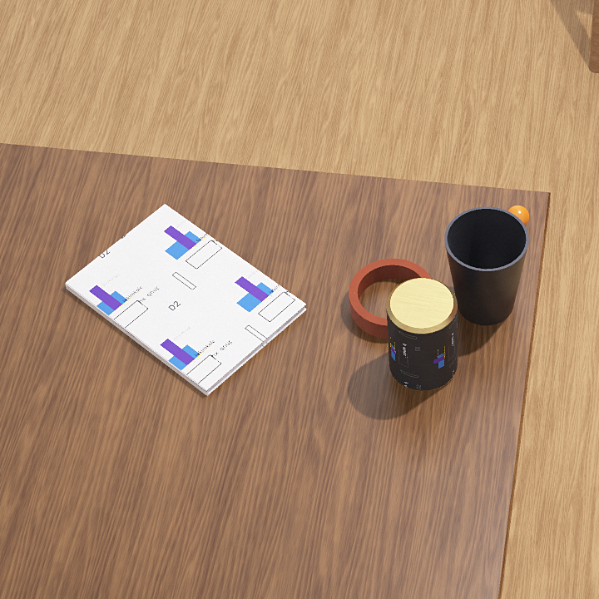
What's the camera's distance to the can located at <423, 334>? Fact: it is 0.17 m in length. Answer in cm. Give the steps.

Actual size = 17.0 cm (as stated)
Edge pixels: (421, 278), (421, 390)
Size in pixels = 390 - 278 = 112 px
Focal length ≈ 1850 px
Depth = focal length × actual size / size in pixels = 1850 × 17.0 / 112 = 280.8 cm
